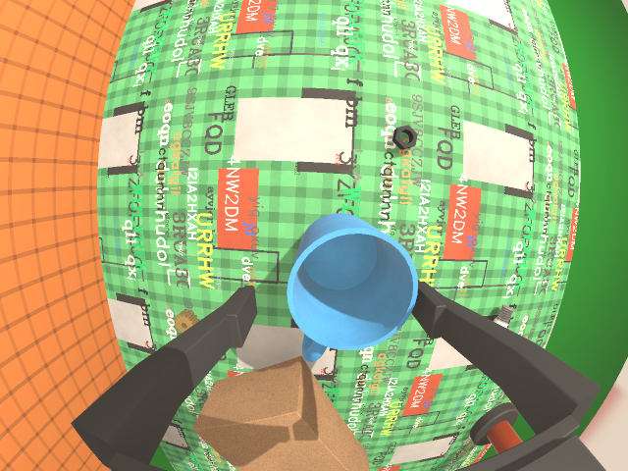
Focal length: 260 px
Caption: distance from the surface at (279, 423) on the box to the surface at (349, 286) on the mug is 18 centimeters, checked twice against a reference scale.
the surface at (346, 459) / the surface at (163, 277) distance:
36.1 centimeters
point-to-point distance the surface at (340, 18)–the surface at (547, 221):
42.6 centimeters
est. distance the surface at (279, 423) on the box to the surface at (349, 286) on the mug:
18 centimeters
